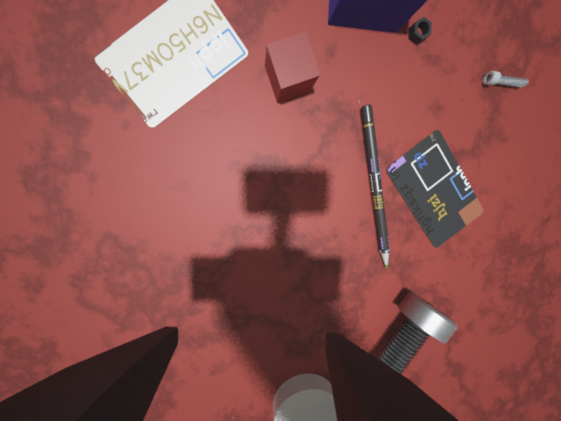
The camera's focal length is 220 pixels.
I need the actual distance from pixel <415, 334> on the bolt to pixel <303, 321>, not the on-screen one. 88 mm
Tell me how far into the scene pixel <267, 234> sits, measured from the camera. 172 mm
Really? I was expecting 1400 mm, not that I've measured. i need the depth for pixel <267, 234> 172 mm
